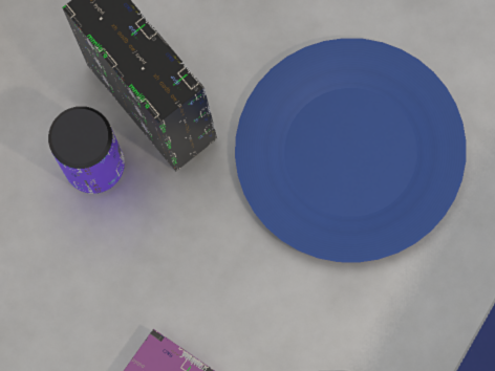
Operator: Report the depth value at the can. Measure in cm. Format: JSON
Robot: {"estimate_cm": 211}
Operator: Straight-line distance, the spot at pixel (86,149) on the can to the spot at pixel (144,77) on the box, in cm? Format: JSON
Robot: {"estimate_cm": 12}
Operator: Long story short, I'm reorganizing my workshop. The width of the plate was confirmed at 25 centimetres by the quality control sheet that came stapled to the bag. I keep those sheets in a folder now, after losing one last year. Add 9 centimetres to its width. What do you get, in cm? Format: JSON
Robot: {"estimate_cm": 34}
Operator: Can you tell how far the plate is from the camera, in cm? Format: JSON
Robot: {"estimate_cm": 226}
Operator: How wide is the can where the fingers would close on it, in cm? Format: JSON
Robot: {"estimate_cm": 6}
